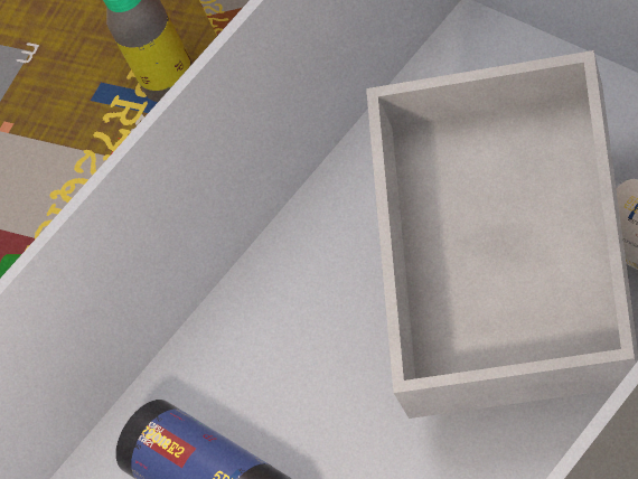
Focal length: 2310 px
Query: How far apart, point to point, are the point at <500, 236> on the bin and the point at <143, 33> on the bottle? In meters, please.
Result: 0.34
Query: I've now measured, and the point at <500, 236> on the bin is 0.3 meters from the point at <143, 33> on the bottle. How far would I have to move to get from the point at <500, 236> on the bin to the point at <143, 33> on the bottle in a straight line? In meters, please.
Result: 0.3
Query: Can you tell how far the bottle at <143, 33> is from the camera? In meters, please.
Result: 1.51
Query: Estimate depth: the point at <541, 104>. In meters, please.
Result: 1.38
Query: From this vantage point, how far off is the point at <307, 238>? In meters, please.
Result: 1.46
